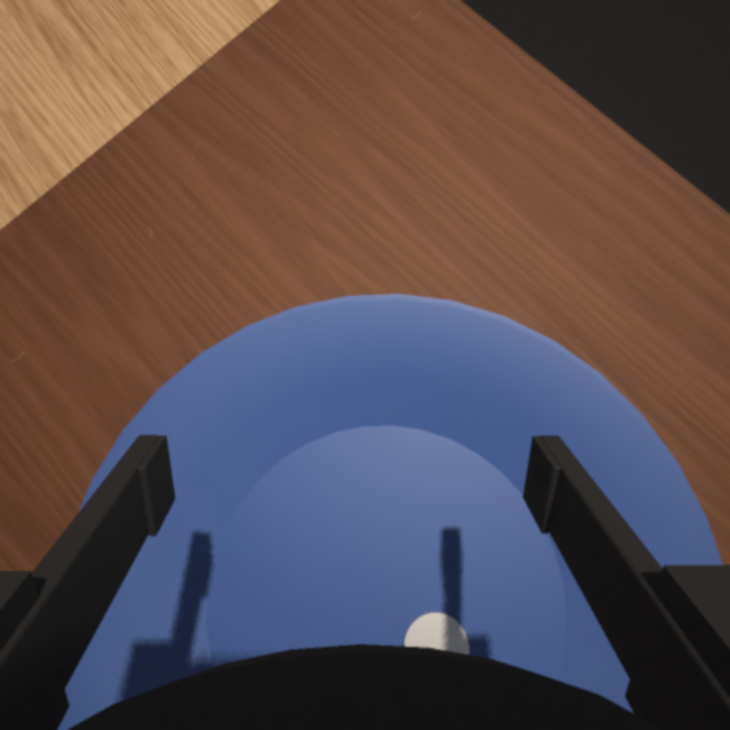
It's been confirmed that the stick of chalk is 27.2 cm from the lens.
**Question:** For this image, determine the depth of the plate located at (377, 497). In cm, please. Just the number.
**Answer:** 21

